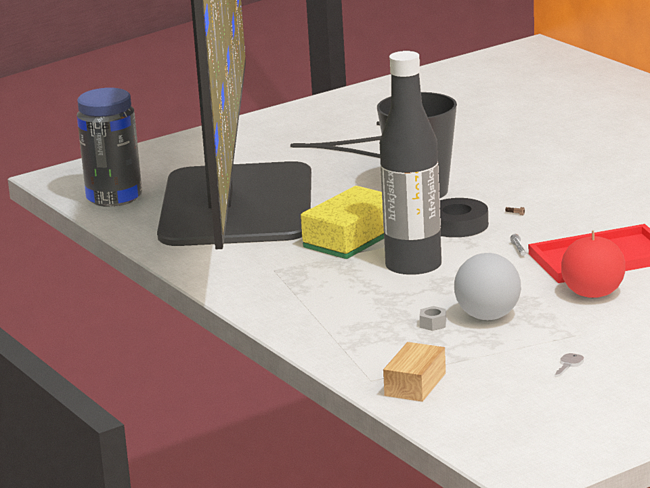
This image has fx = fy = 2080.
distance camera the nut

2.06 m.

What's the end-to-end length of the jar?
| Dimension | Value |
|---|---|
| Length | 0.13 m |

0.13 m.

